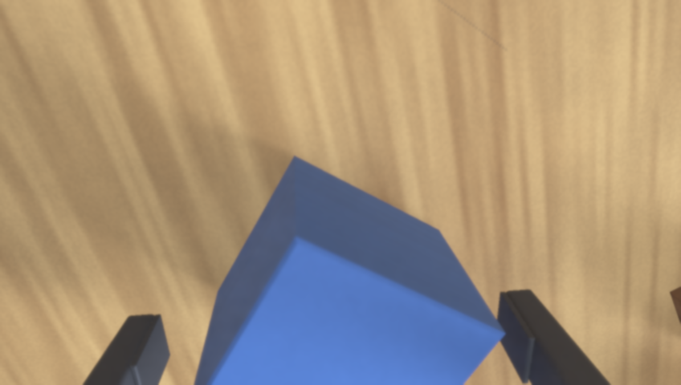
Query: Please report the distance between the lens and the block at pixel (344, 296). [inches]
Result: 2.8
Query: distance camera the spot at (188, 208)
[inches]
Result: 4.1
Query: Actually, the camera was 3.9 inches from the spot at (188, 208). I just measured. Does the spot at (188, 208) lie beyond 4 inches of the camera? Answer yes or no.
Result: no
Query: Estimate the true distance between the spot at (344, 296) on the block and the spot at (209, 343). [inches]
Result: 1.3
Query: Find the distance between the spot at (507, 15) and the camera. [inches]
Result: 3.6
